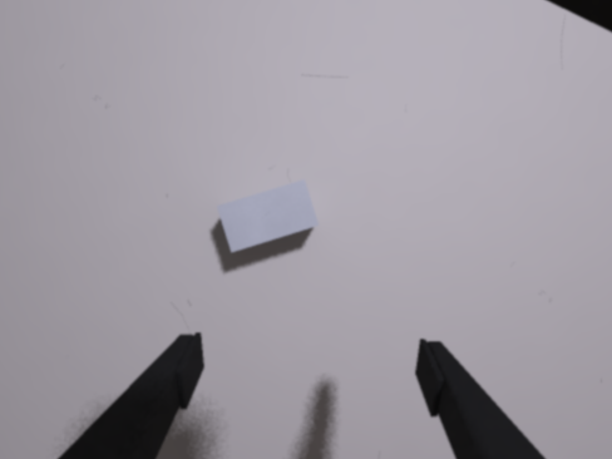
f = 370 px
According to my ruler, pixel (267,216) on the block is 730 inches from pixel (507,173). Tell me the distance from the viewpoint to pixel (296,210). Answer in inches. 6.7 inches.
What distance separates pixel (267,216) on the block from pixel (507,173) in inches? That 730 inches doesn't fit this picture. I'd estimate 5.3 inches.
